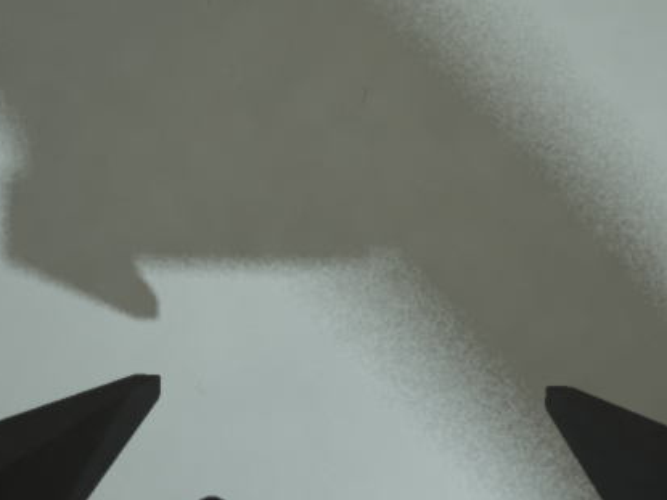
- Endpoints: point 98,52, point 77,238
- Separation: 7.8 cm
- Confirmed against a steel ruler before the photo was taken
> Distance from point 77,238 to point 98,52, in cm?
7.8 cm
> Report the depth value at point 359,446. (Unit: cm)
20.5 cm
